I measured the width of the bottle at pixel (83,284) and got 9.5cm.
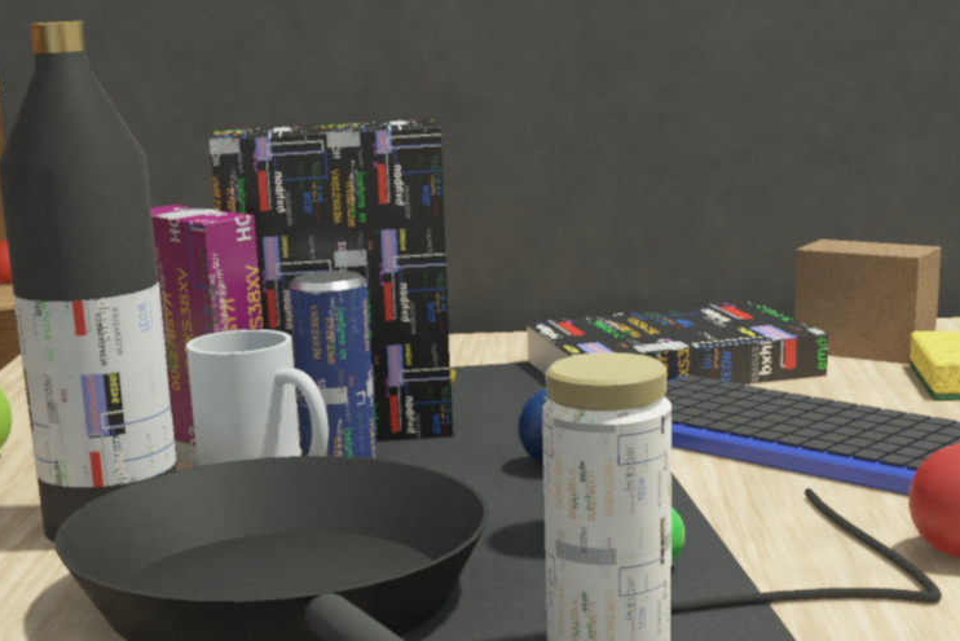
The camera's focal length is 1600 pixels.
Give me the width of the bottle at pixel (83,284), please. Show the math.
Actual size ≈ 9.5 cm, as given
So the width is 9.5 cm.
